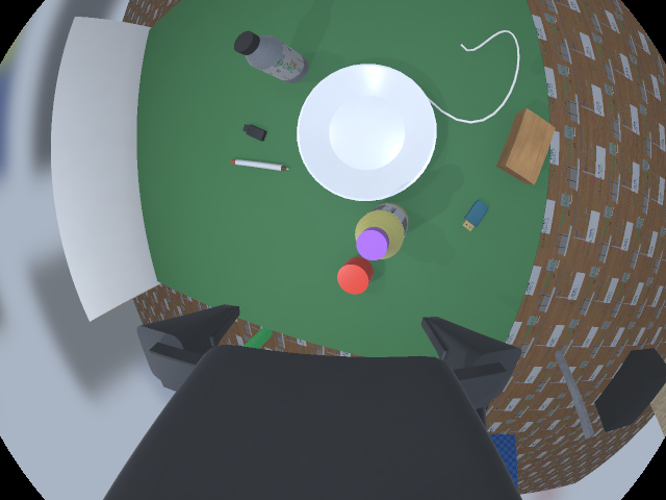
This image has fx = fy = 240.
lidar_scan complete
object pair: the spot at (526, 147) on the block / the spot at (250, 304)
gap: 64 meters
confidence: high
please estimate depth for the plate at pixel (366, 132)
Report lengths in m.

0.284 meters

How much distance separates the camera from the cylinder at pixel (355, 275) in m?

0.328 meters

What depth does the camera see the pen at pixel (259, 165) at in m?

0.354 meters

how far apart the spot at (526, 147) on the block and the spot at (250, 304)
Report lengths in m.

Roughly 0.545 meters. The 64 meters figure must have the wrong number or unit.

